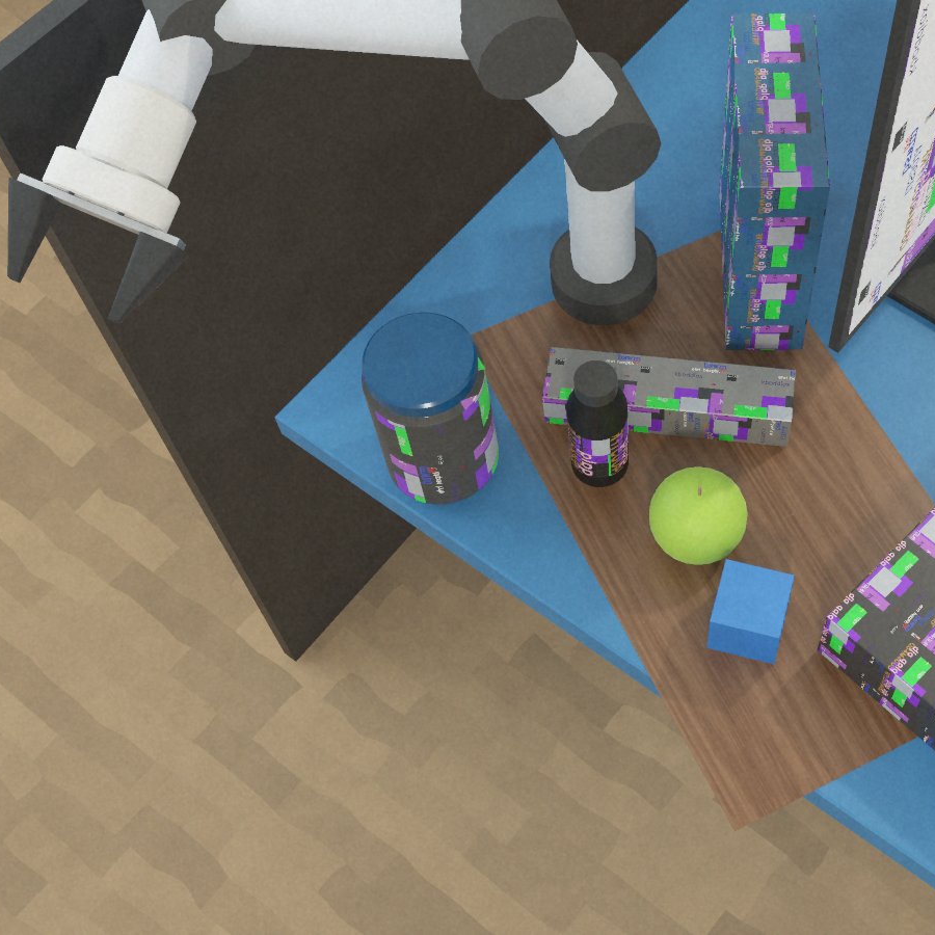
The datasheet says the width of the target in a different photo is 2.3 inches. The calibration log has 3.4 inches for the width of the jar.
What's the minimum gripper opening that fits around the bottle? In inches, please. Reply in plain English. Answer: The bottle measures 1.8 inches across.
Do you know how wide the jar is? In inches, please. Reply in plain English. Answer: The width across the jar works out to 3.4 inches.
